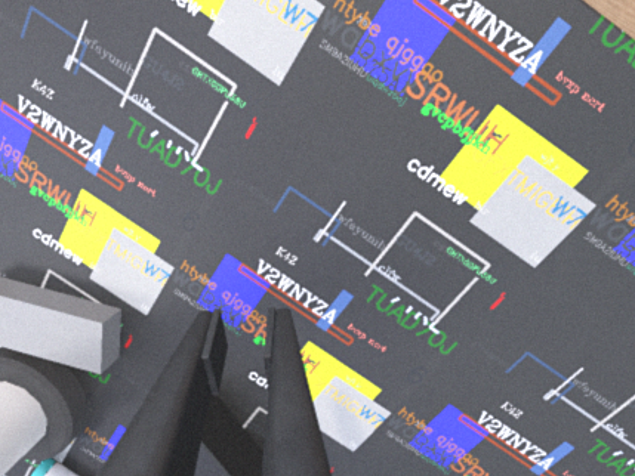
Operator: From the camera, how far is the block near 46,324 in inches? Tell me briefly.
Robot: Roughly 10 inches from the viewpoint.
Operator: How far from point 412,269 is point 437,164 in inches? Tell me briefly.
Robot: Straight line: 2.3 inches.
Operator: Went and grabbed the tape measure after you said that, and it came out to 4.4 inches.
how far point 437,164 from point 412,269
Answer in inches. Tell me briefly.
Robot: Straight line: 4.4 inches.
